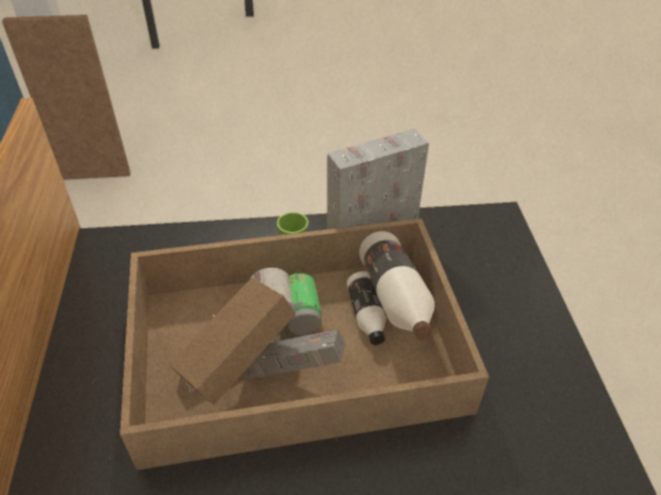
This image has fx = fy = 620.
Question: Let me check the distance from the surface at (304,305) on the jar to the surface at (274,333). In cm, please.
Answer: 14.1 centimetres.

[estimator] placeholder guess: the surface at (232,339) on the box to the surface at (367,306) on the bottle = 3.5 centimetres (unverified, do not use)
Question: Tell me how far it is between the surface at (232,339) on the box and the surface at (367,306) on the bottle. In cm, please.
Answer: 30.3 centimetres.

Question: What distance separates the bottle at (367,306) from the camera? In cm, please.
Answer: 122.2 centimetres.

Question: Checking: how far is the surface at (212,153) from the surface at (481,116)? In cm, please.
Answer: 149.1 centimetres.

